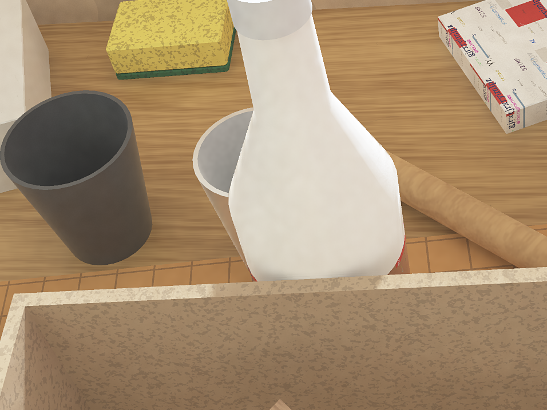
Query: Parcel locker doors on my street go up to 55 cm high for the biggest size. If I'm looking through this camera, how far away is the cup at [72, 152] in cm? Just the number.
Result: 68.9
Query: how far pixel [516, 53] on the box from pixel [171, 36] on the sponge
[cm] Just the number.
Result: 26.2
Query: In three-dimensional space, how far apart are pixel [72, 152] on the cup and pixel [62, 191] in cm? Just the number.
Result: 8.6
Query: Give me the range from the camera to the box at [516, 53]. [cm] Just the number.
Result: 71.6
